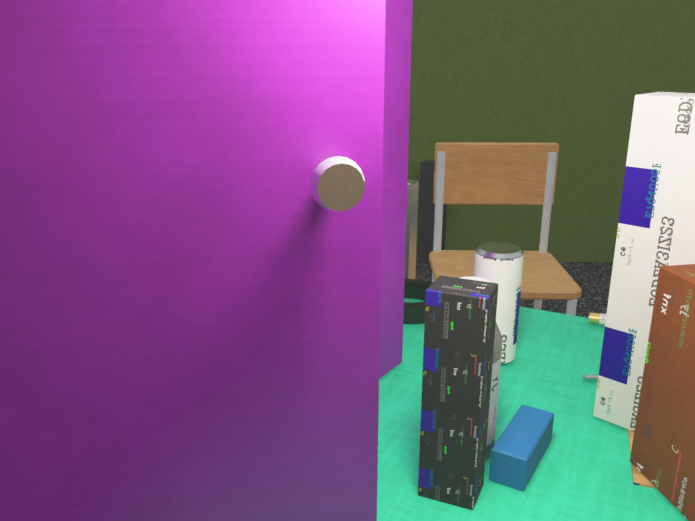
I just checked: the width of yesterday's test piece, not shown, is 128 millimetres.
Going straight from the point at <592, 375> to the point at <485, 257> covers 171 millimetres.
